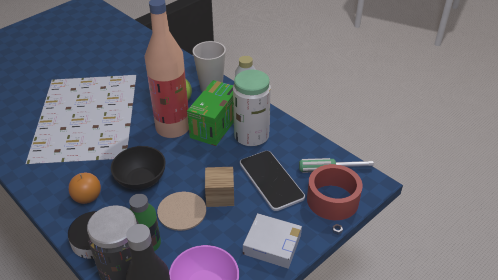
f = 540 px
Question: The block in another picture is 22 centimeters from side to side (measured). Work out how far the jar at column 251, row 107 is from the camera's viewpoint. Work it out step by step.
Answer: Real size ≈ 7.2 cm
Endpoints: (233, 107), (269, 107)
Size in the image = 269 − 233 = 36 px
Distance from the camera = focal length × real size / size in the image = 540 × 7.2 / 36 = 108.0 cm
